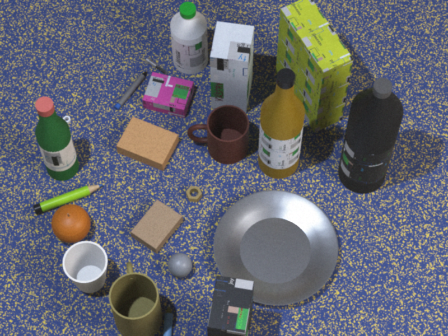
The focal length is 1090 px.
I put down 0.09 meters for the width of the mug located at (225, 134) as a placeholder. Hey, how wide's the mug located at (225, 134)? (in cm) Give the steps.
Depth ≈ 200.4 cm
Opposite edges: (207, 117), (247, 151)
Size in the image = √((247 − 207)² + (151 − 117)²) = 52 px
Actual size = depth × size in the image / focal length = 200.4 × 52 / 1090 = 9.6 cm
